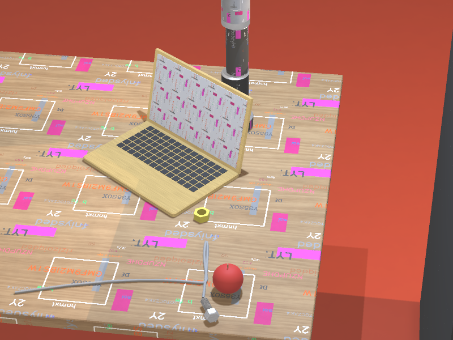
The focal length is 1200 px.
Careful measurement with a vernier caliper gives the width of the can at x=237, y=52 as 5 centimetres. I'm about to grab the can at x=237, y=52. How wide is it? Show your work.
Real size ~ 5.0 cm, as given
No estimate is needed, so the answer is 5.0 cm.
